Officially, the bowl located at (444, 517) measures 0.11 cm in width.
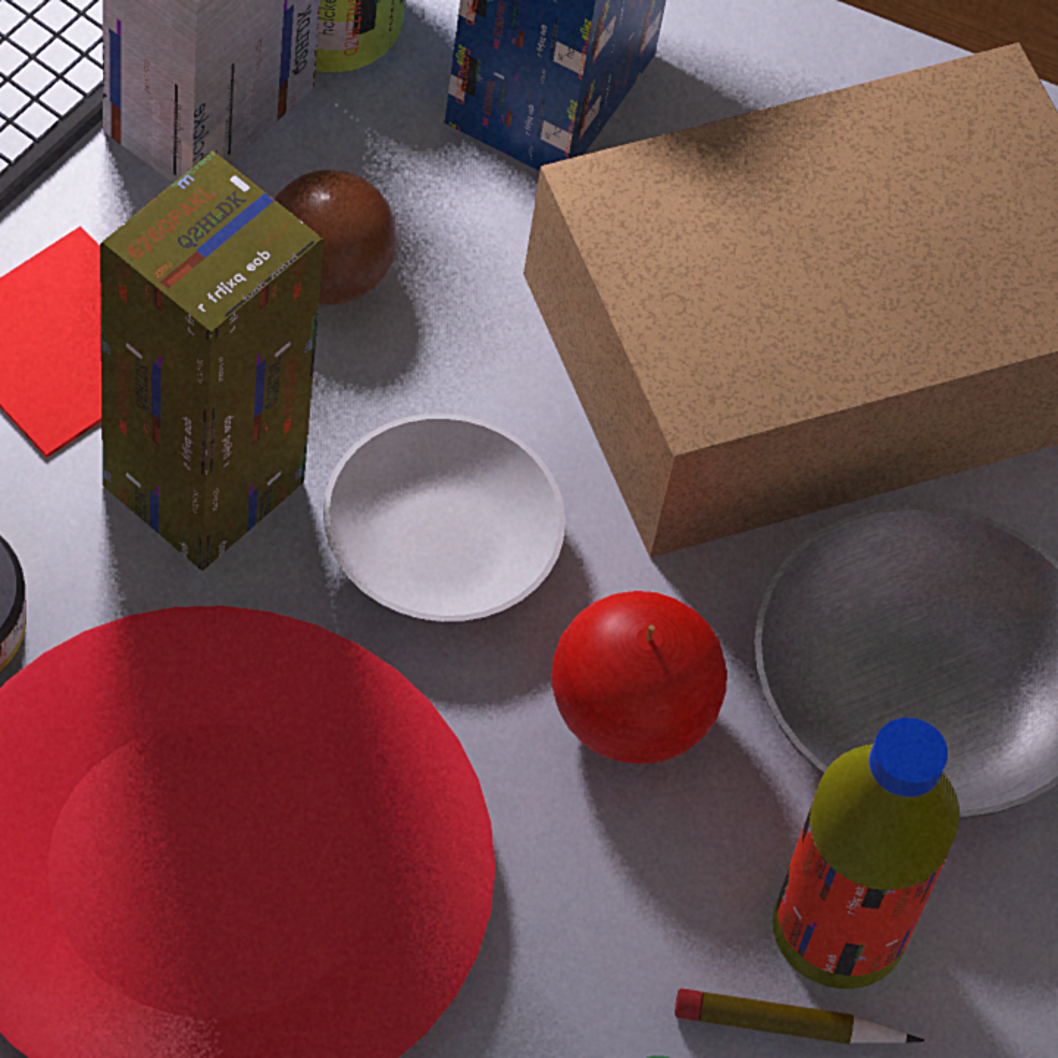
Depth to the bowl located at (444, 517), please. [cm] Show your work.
0.11 cm can't be right, so I'll go by the picture.
True span ≈ 11.4 cm
Endpoints: (324, 517), (565, 517)
Span in pixels = 565 − 324 = 241 px
Focal length ≈ 3680 px
Depth = focal length × true span / span in pixels = 3680 × 11.4 / 241 = 174.1 cm
